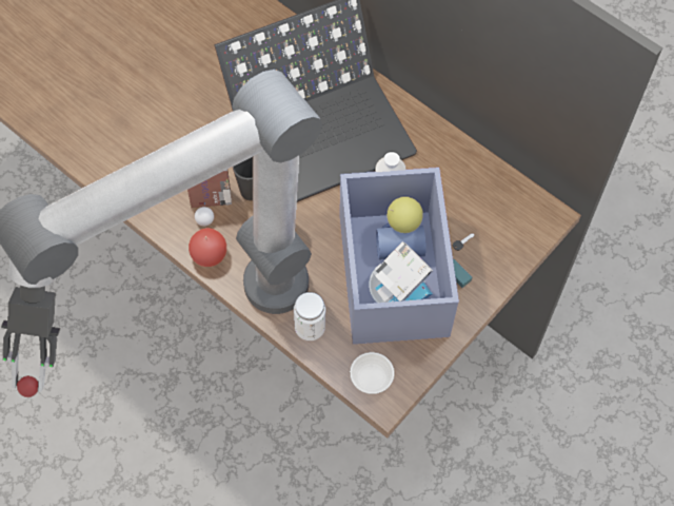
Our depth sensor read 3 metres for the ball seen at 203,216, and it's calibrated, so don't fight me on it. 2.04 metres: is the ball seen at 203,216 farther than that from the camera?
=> Yes
